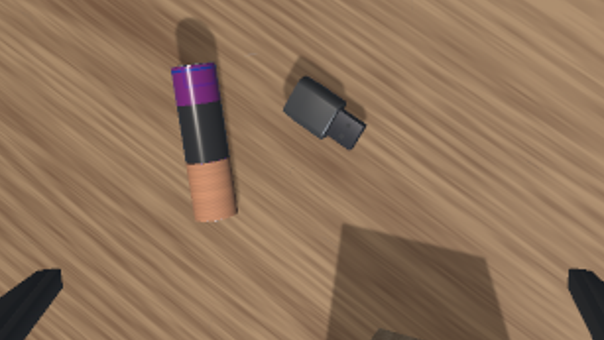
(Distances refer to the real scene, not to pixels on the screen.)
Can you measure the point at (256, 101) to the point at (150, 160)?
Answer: 6.1 centimetres
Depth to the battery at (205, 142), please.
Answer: 30.6 centimetres
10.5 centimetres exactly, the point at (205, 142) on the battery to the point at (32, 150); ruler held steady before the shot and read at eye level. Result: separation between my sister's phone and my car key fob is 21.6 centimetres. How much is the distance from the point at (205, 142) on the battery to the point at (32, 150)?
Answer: 10.5 centimetres
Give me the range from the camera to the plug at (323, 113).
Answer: 29 centimetres
